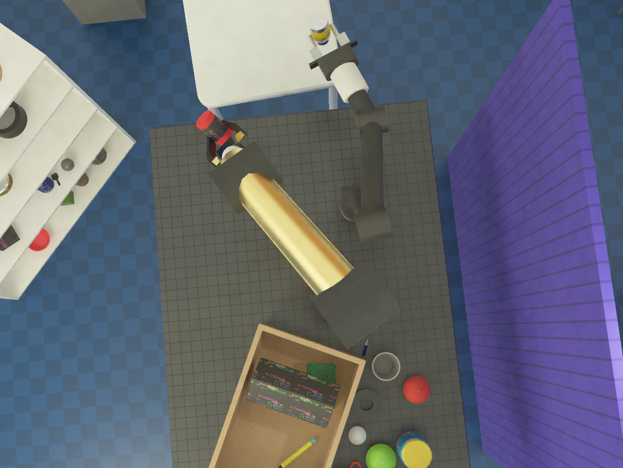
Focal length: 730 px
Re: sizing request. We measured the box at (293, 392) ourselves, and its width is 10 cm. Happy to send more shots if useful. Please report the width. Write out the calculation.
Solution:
Physical size ~ 10.0 cm, as given
There's nothing to calculate: the width is 10.0 cm.
